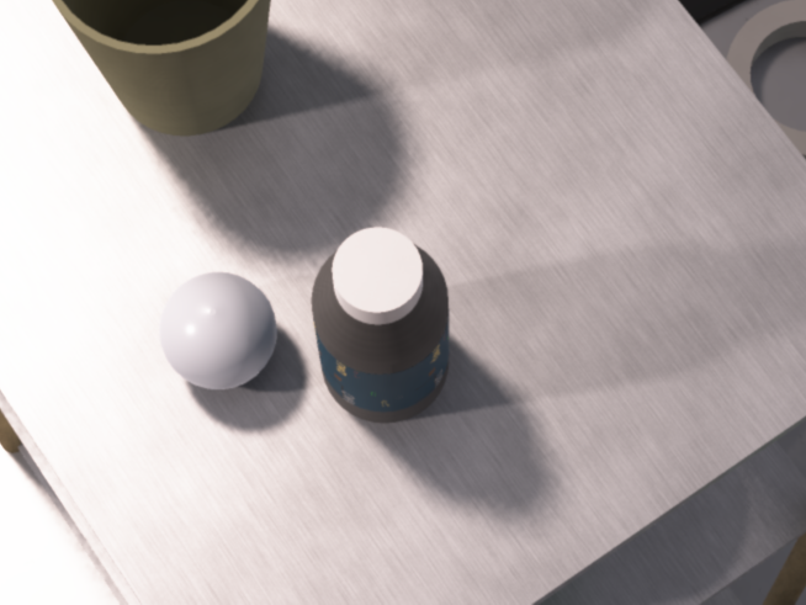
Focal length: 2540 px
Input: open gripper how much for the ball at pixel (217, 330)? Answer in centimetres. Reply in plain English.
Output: The width of the ball at pixel (217, 330) is 4.2 centimeters.
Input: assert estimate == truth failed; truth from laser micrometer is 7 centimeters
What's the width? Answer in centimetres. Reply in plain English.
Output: The ball at pixel (217, 330) measures 7 centimeters across.
